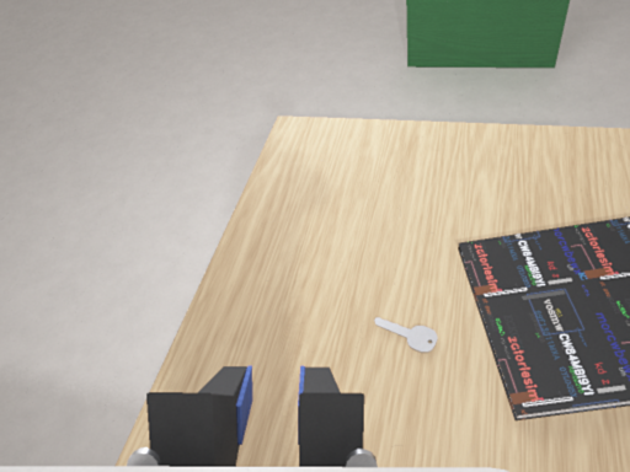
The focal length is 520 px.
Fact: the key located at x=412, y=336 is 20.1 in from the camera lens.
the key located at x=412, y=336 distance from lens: 20.1 in.
